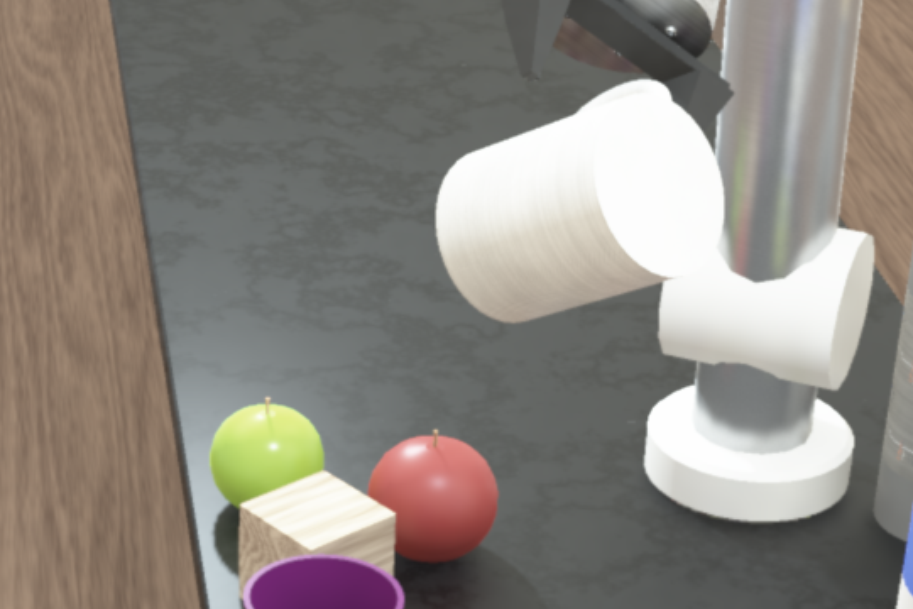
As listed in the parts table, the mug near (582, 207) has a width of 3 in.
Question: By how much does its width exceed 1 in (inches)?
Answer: 2

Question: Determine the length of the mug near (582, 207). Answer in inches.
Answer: 5

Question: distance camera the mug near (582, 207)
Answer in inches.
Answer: 42

